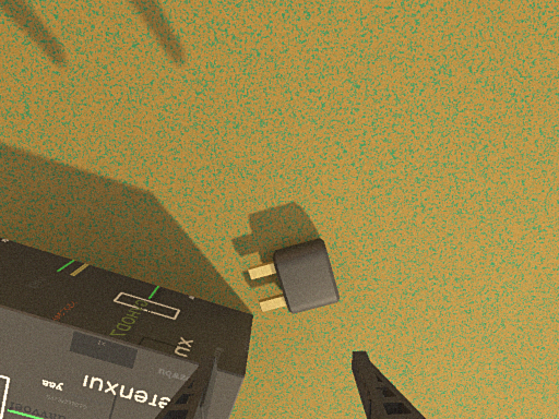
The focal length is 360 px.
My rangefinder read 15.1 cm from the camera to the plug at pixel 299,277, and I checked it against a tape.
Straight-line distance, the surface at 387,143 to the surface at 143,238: 11.4 cm.
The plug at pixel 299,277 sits 15.1 cm from the camera.
